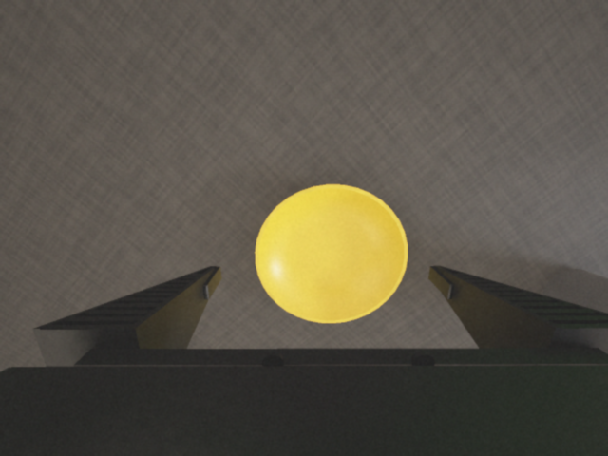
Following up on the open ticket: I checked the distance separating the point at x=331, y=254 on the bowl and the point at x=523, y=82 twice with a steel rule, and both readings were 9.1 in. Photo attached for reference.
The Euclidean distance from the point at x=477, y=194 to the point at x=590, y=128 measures 4.3 in.
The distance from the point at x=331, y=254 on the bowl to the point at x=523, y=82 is 9.1 in.
